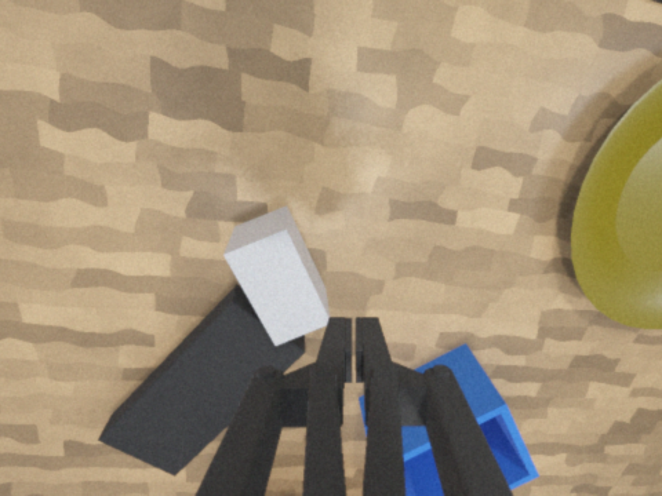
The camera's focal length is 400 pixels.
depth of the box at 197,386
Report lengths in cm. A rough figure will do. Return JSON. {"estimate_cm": 25}
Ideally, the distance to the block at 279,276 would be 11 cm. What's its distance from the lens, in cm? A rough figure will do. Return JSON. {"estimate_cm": 21}
